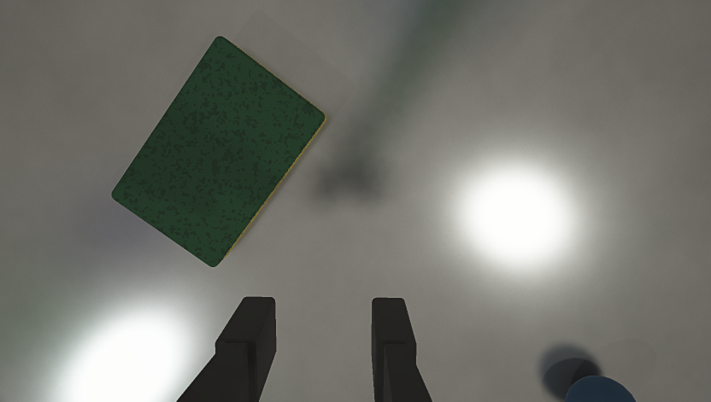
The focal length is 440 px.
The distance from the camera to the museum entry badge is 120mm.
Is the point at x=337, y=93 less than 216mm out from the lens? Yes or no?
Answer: no
